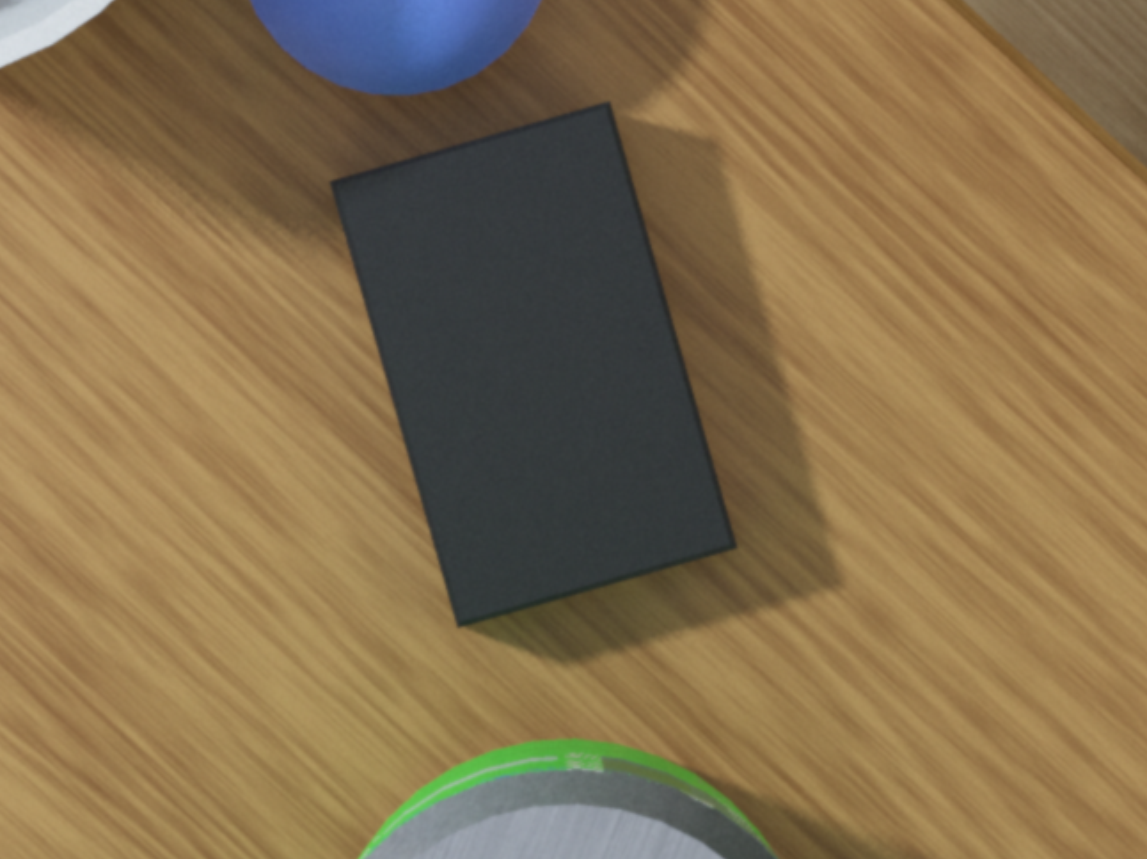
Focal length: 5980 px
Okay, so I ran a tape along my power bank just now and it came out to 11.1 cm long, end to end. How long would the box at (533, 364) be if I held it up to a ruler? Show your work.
Distance from the camera ~ 80.1 cm
Edge pixels: (469, 141), (597, 588)
Size in pixels = sqrt((597 - 469)**2 + (588 - 141)**2) = 465 px
Actual size = distance from the camera * size in pixels / focal length = 80.1 * 465 / 5980 = 6.2 cm
